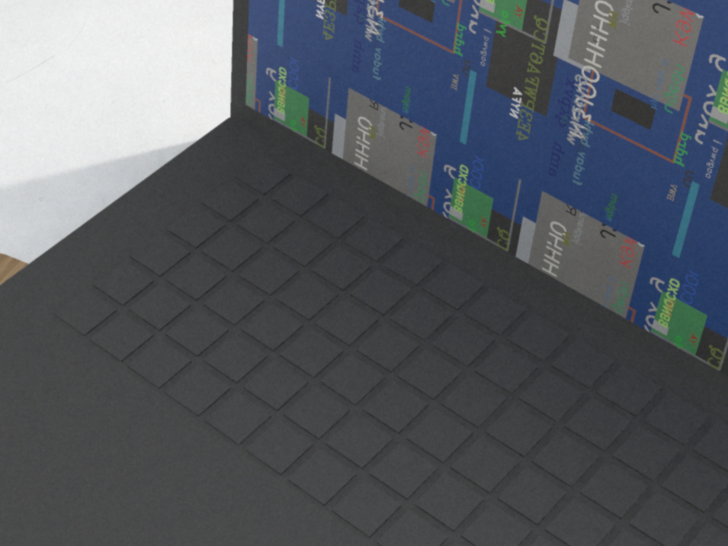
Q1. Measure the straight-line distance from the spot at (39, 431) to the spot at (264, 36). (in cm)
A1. 18

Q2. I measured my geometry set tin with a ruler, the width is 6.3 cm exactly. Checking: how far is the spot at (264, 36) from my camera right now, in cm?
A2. 58.7

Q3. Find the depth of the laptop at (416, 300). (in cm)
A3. 54.9

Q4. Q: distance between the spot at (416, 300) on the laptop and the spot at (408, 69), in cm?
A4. 8.4

